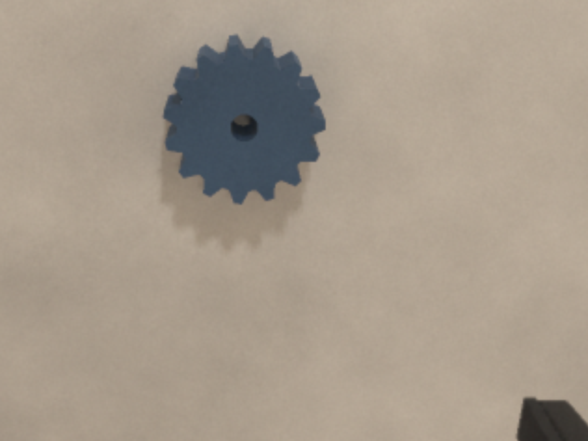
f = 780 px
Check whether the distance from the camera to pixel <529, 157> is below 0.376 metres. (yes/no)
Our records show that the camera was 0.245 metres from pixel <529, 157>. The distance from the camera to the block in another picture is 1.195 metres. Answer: Yes.
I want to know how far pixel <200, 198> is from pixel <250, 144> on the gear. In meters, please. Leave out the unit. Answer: 0.032
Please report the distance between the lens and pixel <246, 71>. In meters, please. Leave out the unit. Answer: 0.212
